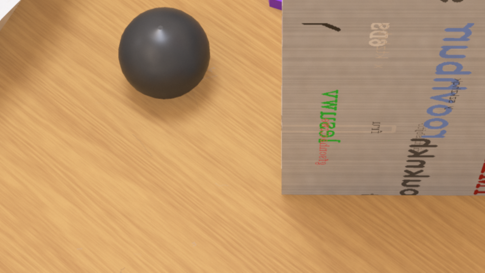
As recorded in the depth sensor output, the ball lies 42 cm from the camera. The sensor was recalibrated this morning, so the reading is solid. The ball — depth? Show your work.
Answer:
Depth = 42.0 cm (your figure)
So the depth is 42.0 cm.
